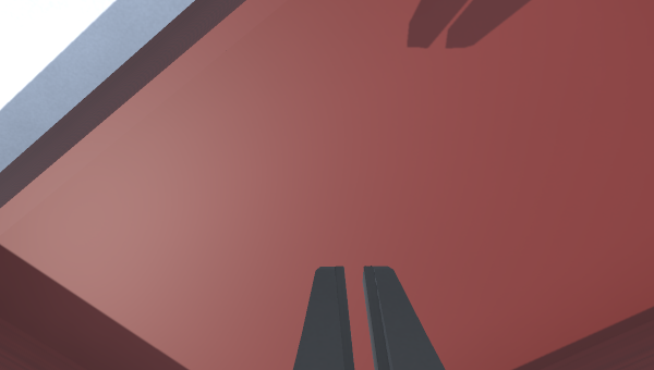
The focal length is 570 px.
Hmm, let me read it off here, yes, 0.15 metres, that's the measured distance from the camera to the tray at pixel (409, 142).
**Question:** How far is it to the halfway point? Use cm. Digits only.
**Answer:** 7.5

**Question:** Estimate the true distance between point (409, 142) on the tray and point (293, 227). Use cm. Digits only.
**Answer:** 4.2

